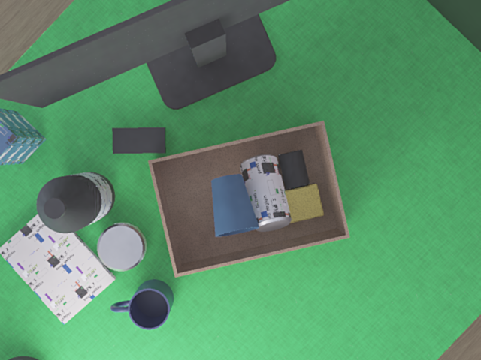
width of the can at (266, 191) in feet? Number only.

0.2

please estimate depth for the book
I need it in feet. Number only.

4.8

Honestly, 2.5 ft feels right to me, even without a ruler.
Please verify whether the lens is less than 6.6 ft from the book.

Yes.

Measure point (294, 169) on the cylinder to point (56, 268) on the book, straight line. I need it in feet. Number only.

1.5

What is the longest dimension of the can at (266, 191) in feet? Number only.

0.4

